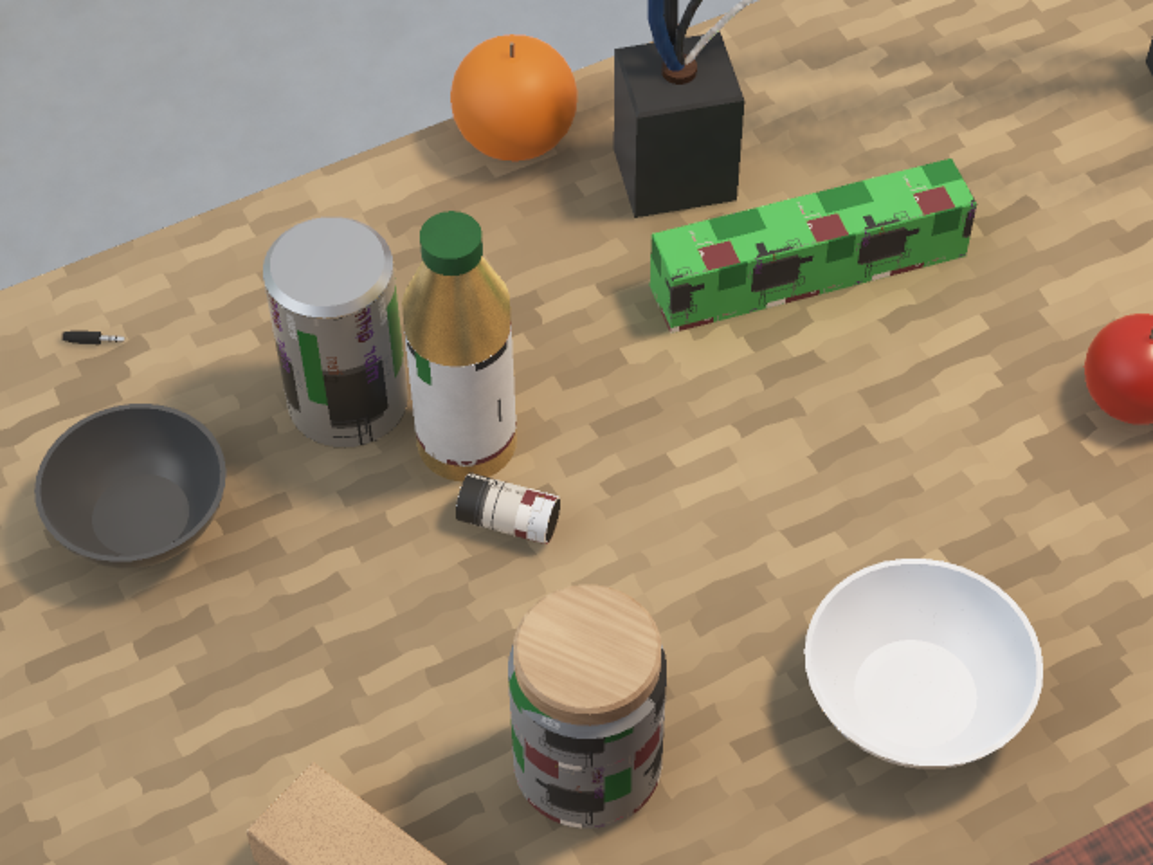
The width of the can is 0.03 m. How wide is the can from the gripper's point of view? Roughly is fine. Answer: 0.03 m
